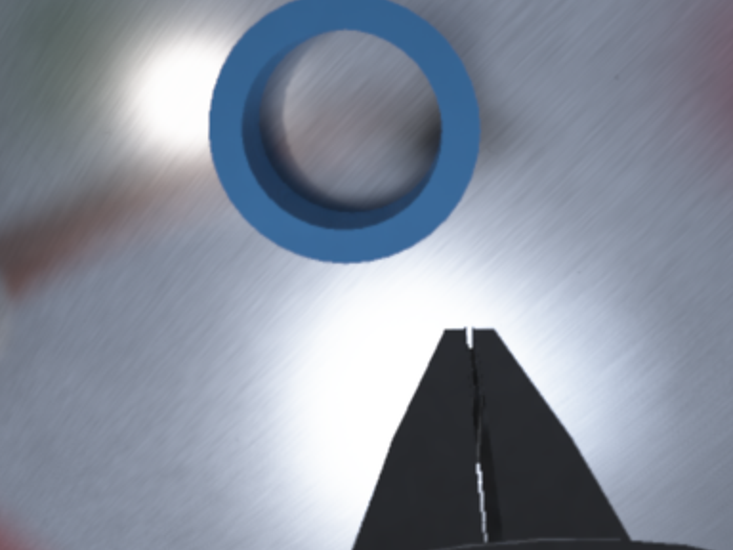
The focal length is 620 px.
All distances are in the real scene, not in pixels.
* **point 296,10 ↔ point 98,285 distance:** 169 mm
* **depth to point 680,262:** 252 mm
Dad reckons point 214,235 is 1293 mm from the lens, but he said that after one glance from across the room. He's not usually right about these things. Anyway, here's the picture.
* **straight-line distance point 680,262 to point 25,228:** 316 mm
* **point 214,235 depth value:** 271 mm
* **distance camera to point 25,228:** 283 mm
